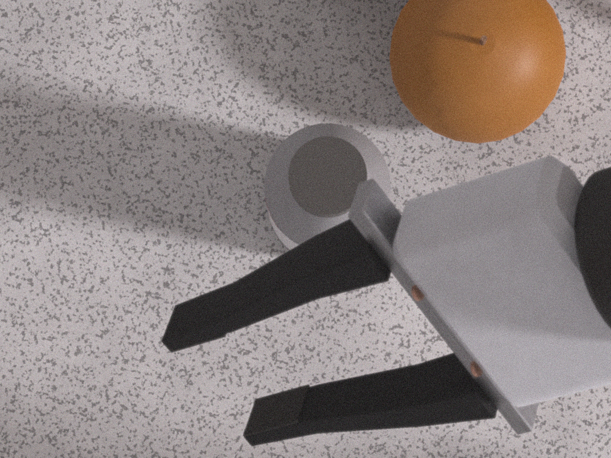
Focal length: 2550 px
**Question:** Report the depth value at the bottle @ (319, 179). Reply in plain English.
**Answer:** It's about 96.7 cm away.

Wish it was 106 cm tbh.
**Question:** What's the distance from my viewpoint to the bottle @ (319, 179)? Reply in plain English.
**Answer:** About 96.7 cm from the camera.

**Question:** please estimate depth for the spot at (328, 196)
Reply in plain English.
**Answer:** Around 96.7 cm.

